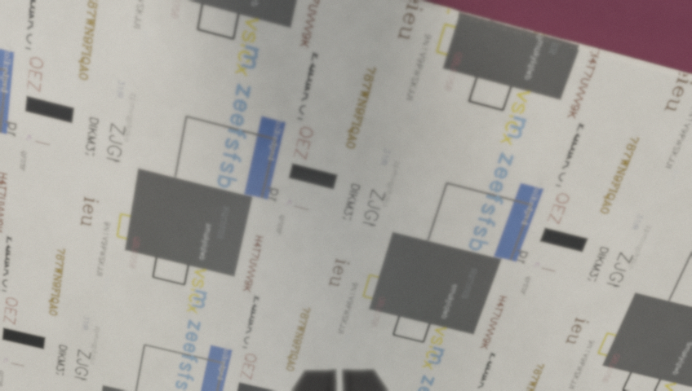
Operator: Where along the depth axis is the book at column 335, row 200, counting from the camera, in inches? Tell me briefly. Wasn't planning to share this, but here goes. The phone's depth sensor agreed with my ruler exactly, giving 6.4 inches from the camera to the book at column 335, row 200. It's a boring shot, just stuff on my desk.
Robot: 6.4 inches from the camera.
